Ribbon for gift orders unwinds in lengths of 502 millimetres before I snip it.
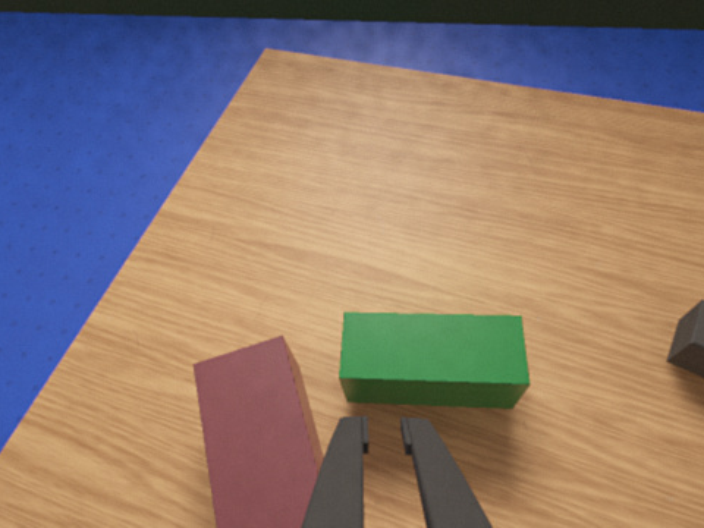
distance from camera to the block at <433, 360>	224 millimetres.
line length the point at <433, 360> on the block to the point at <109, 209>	254 millimetres.
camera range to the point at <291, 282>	299 millimetres.
